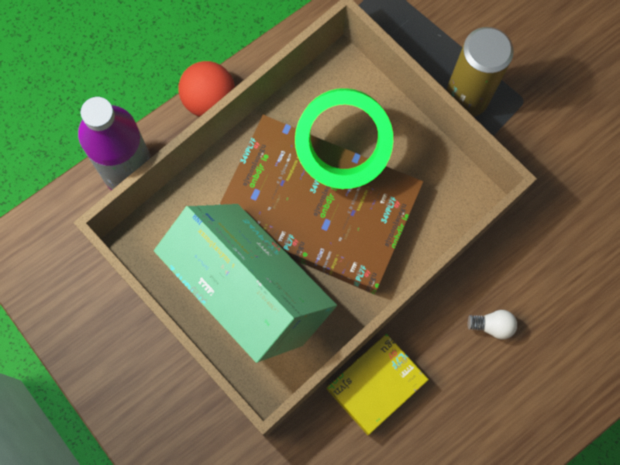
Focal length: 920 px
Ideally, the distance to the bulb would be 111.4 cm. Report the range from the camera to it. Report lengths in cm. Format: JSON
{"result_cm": 100.2}

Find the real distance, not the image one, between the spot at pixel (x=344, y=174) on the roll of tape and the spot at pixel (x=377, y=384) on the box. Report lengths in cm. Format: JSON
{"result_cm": 22.8}

